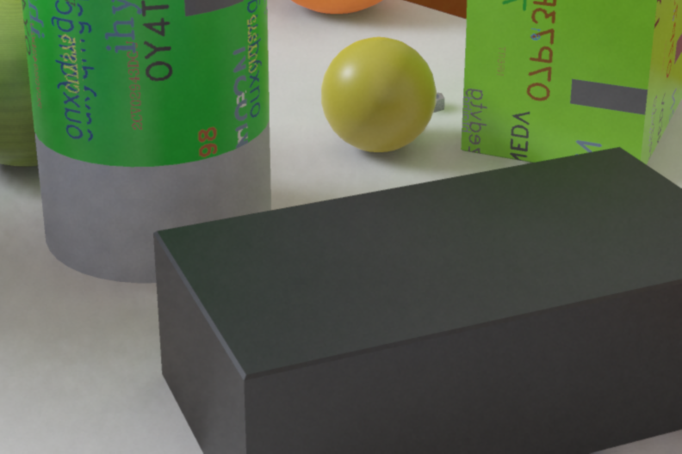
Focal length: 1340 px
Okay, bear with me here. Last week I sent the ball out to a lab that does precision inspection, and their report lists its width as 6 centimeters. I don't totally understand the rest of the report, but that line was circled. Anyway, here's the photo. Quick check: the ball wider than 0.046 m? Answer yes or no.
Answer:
Yes
